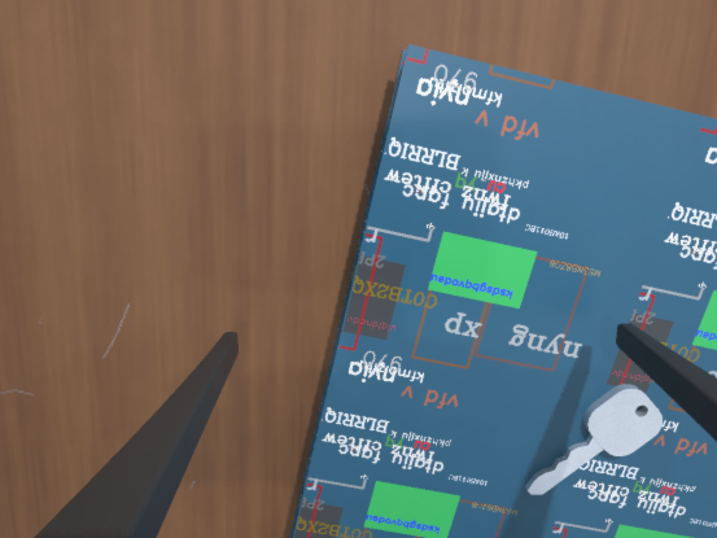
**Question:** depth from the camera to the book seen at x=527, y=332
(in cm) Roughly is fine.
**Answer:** About 17cm

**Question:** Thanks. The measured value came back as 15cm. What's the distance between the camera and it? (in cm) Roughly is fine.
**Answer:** 15cm

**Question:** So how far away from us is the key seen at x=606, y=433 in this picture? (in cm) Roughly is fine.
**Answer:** About 16cm

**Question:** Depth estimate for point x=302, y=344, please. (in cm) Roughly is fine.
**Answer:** About 16cm

